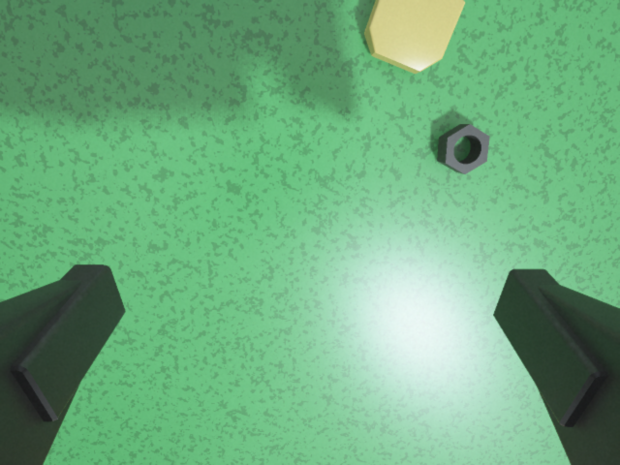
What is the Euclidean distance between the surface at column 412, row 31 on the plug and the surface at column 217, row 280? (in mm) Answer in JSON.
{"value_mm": 119}
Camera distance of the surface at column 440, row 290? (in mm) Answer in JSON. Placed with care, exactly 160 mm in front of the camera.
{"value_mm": 160}
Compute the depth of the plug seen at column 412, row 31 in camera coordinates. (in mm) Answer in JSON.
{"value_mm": 120}
